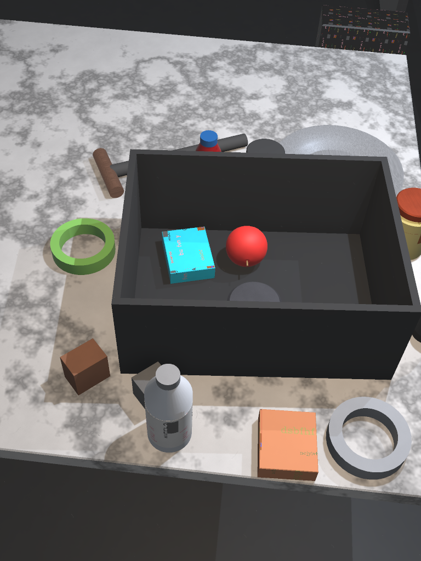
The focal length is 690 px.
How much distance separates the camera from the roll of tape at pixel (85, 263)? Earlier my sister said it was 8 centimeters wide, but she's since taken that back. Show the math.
True span ≈ 10.3 cm
Endpoints: (51, 250), (114, 242)
Apparent span = √((114 - 51)² + (250 - 242)²) = 64 px
Depth = focal length · true span / apparent span = 690 · 10.3 / 64 = 111.0 cm
